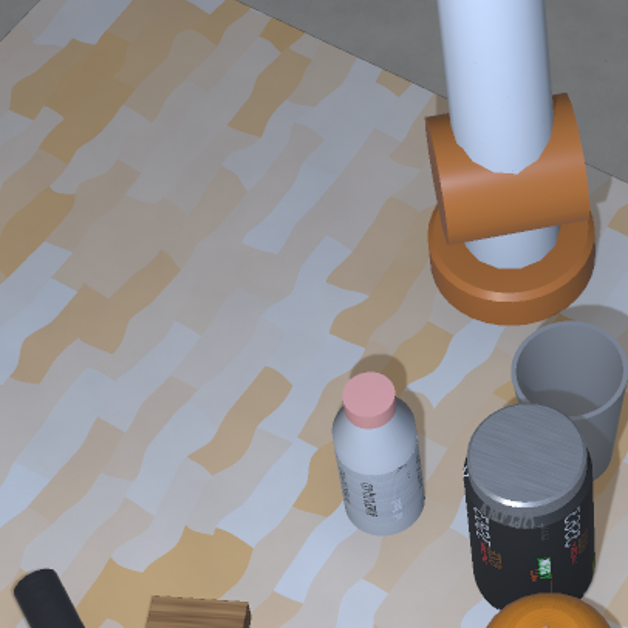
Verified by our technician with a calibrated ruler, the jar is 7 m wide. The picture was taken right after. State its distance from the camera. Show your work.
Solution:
7 m can't be right, so I'll go by the picture.
Physical size ~ 6.9 cm
Endpoints: (468, 511), (593, 498)
Size in pixels = sqrt((593 - 468)**2 + (511 - 498)**2) = 126 px
Focal length ~ 2620 px
Distance = focal length * physical size / size in pixels = 2620 * 6.9 / 126 = 143.5 cm
